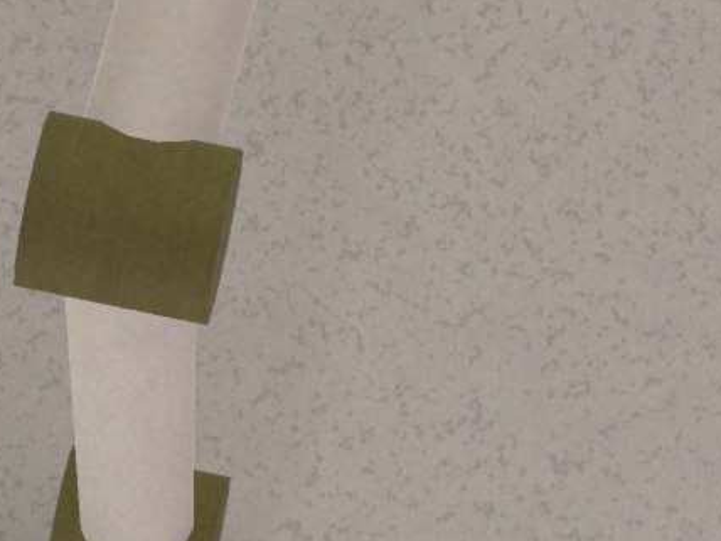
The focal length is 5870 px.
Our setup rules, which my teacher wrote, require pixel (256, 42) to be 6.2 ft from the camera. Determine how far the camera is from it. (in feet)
8.5 ft.
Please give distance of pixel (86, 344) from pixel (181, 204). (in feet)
0.4 ft.
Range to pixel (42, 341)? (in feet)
8.4 ft.
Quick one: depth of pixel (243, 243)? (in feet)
8.5 ft.
